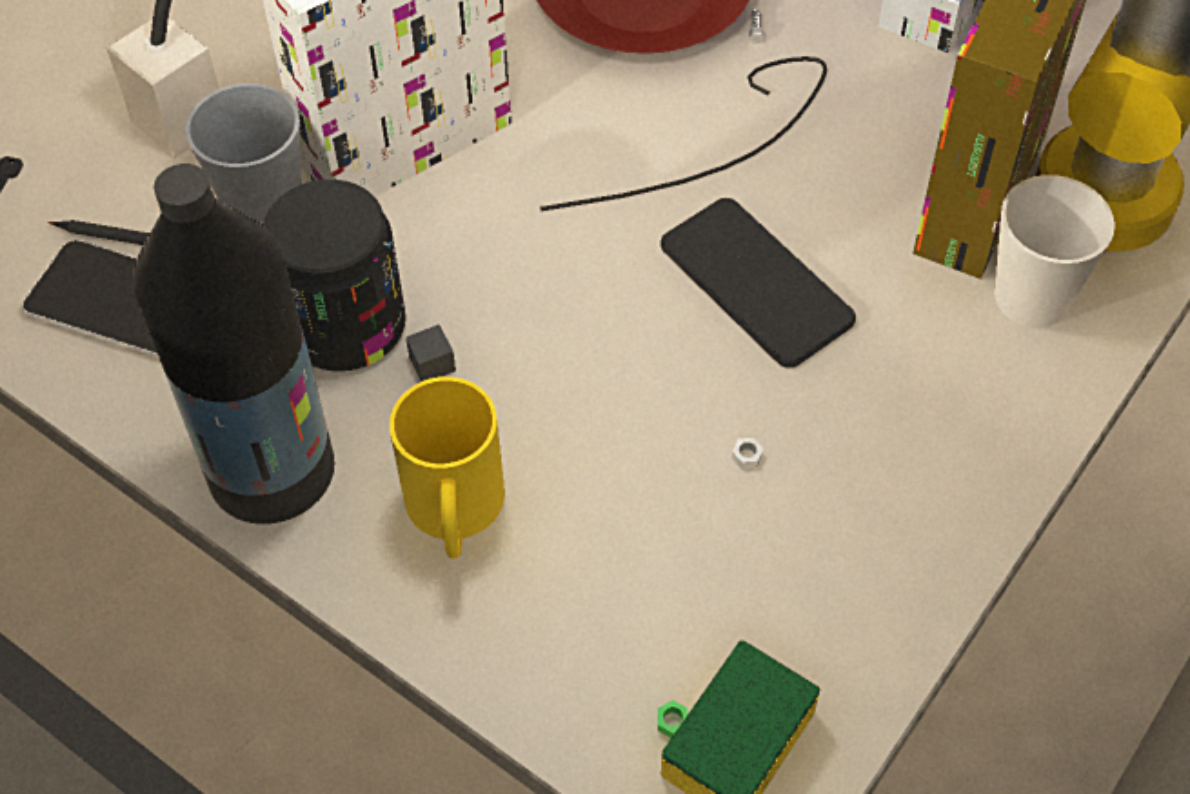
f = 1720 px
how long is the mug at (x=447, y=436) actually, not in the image Around 0.111 meters.
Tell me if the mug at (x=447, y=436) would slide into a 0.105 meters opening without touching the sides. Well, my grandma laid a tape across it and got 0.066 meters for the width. Yes.
